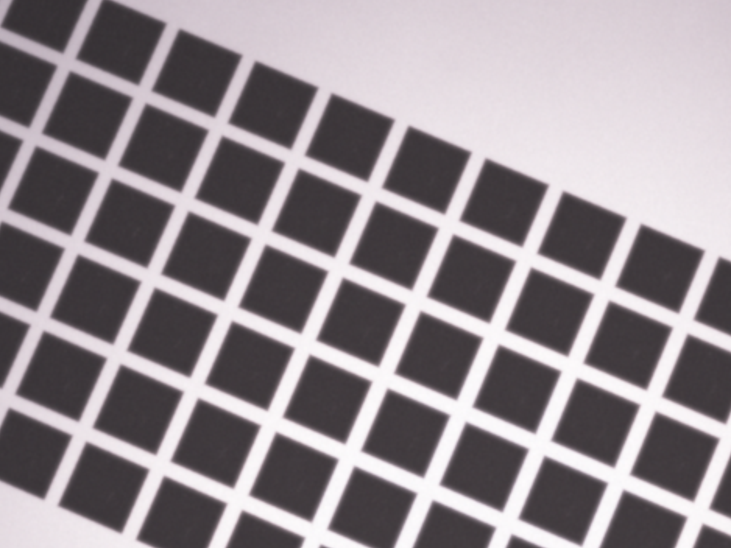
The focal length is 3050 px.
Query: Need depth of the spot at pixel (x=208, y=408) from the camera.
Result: Approximately 684 millimeters
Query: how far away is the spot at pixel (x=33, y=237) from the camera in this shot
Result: Approximately 689 millimeters
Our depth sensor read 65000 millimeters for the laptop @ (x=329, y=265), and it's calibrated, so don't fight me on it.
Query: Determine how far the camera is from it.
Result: 65000 millimeters can't be right. It looks like about 691 millimeters.
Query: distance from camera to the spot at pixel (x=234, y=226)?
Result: Approximately 692 millimeters
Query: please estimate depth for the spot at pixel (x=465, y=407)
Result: Approximately 687 millimeters
